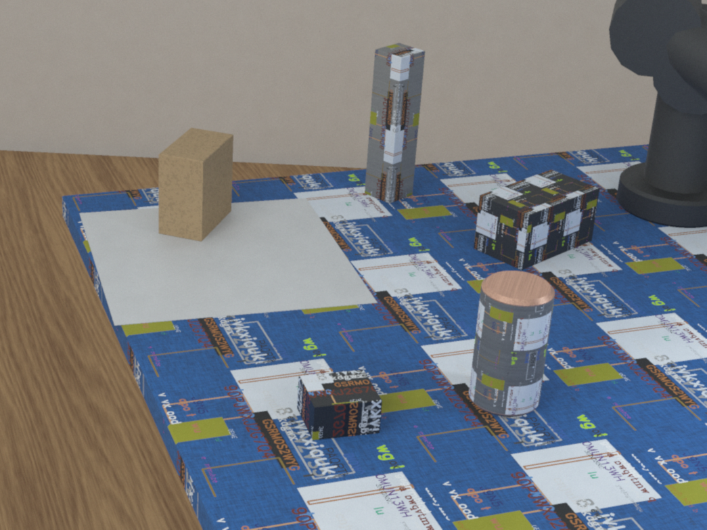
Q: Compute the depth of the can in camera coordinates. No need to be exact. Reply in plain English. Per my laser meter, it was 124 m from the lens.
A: About 124 cm, going by the photo. Is 124 m a typo?
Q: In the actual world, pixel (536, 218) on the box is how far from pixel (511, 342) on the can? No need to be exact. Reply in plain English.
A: It comes to 33 cm.
